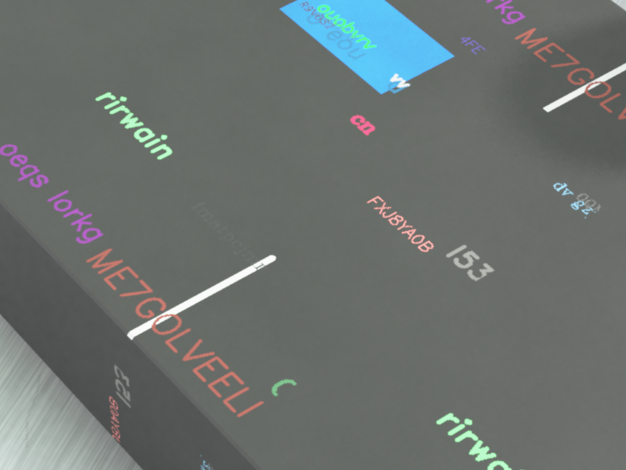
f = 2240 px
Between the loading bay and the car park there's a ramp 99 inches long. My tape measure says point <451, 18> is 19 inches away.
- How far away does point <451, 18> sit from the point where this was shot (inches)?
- 19 inches
